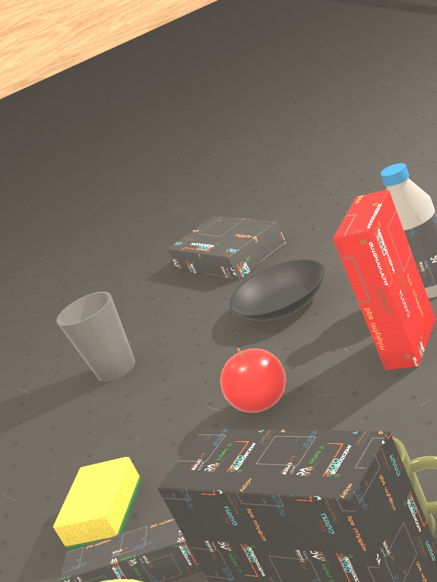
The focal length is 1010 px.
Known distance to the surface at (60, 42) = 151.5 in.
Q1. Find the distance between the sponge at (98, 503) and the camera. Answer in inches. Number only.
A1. 43.1

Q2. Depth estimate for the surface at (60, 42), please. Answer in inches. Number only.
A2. 151.5

